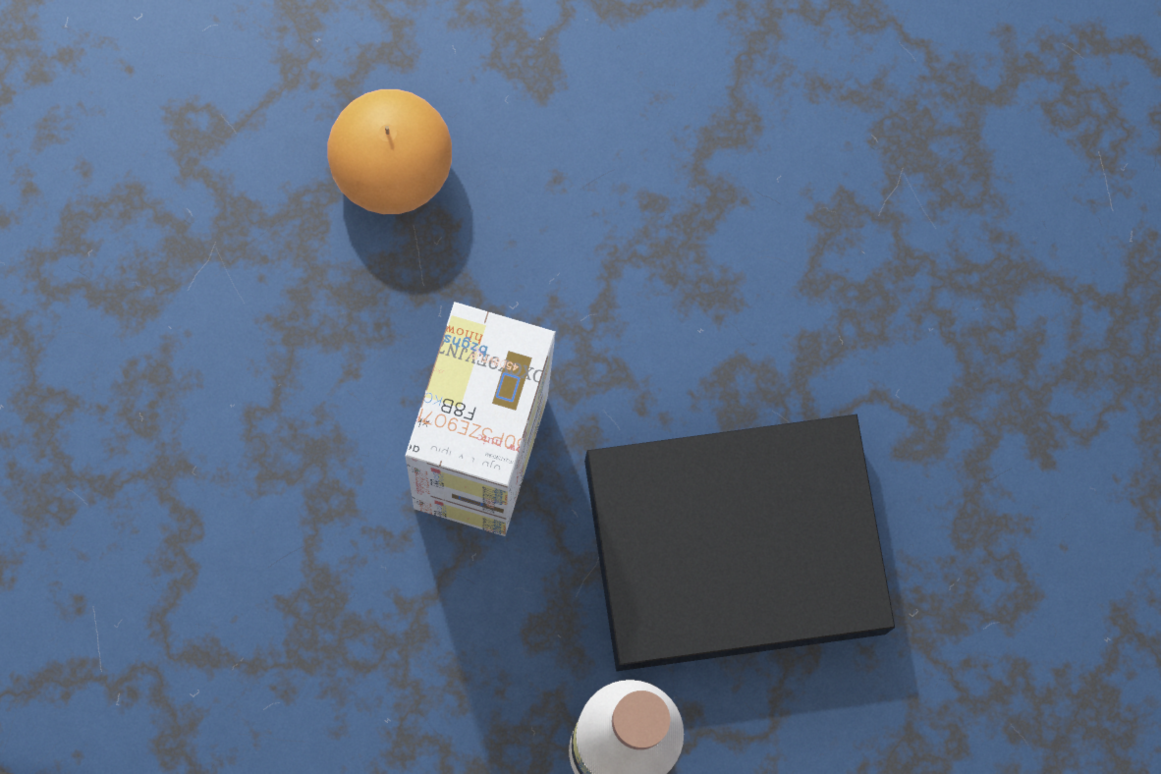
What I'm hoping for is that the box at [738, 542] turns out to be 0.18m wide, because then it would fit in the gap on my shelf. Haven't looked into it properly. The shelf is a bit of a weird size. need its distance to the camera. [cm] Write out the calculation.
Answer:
Real size ≈ 17.4 cm
Endpoints: (599, 561), (875, 523)
Apparent size = √((875 - 599)² + (561 - 523)²) = 279 px
Focal length ≈ 2310 px
Distance = focal length · real size / apparent size = 2310 · 17.4 / 279 = 144.1 cm
